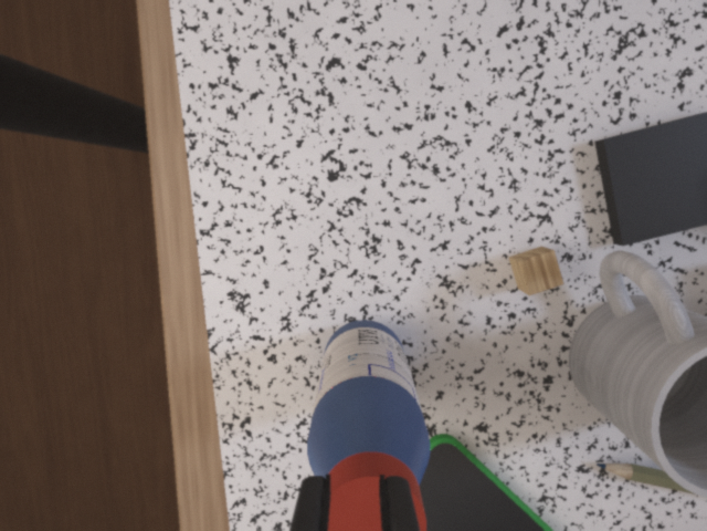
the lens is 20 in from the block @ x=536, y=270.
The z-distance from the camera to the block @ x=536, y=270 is 20 in.
